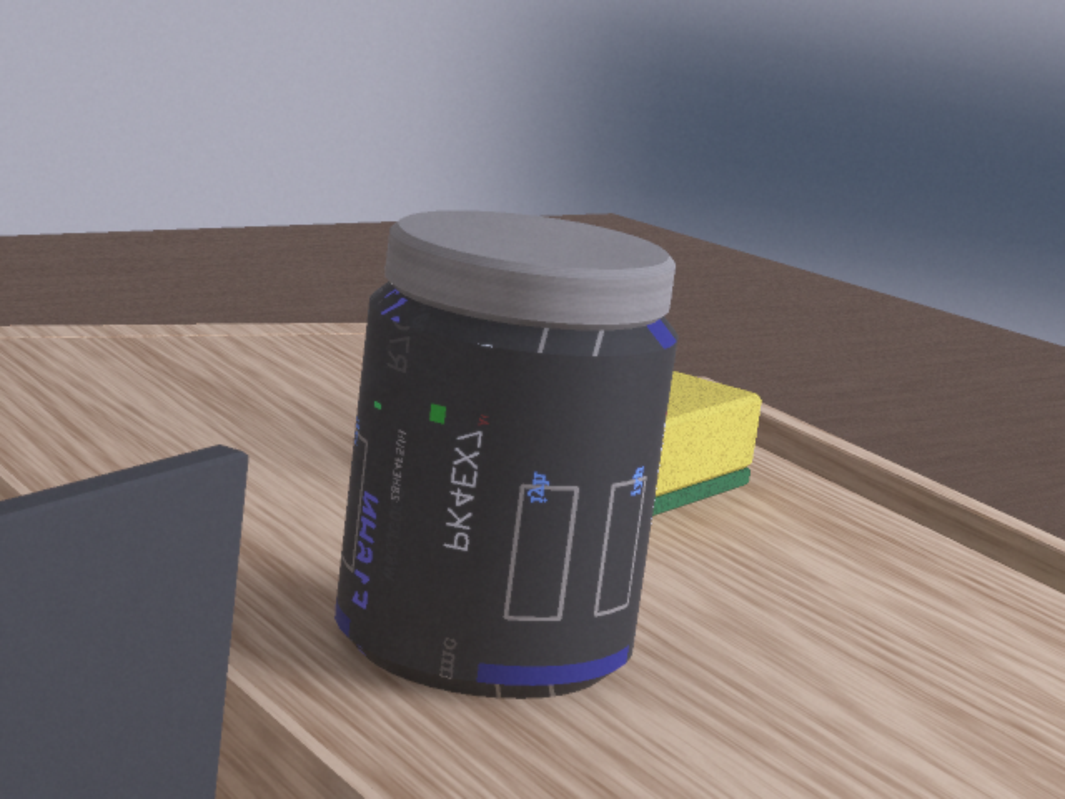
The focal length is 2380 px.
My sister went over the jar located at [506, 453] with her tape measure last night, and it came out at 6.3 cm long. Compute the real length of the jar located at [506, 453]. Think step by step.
Actual span = 6.3 cm, as given
There's nothing to calculate: the length is 6.3 cm.
